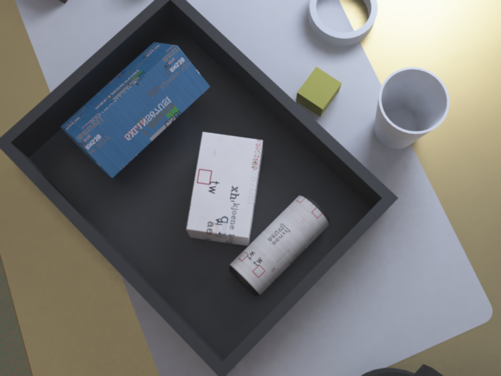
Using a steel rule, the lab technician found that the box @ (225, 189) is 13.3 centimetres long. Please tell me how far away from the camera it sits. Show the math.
True size: about 13.3 cm (your figure)
Edge pixels: (216, 241), (232, 136)
Apparent size = sqrt((232 - 216)^2 + (241 - 136)^2) = 106 px
Focal length: about 700 px
Depth = focal length * true size / apparent size = 700 * 13.3 / 106 = 87.8 cm
